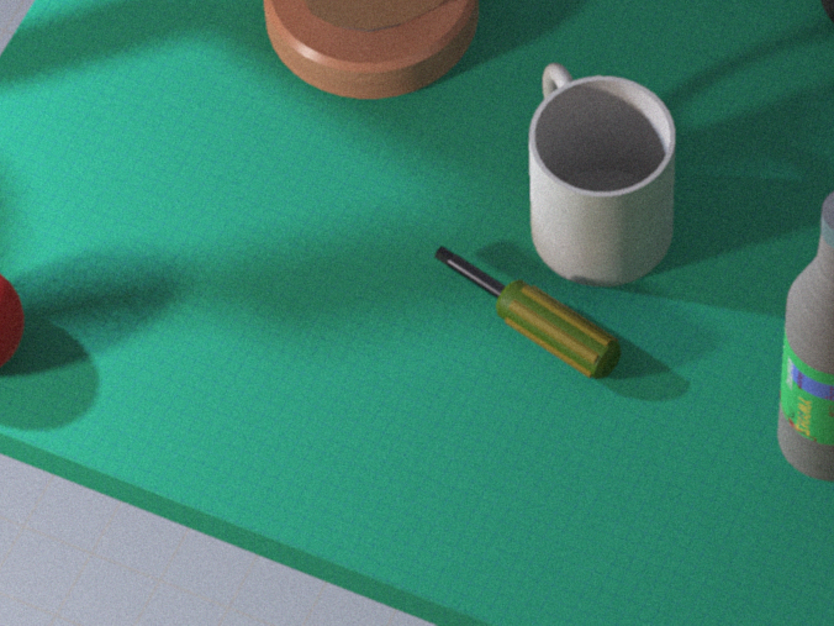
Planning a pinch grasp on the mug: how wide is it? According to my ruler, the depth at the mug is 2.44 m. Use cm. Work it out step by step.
Distance from the camera = 244.0 cm (your figure)
Edges: (531, 174), (672, 174)
Size in the image = 672 - 531 = 141 px
Focal length ≈ 4260 px
Real size = distance from the camera · size in the image / focal length = 244.0 · 141 / 4260 = 8.1 cm
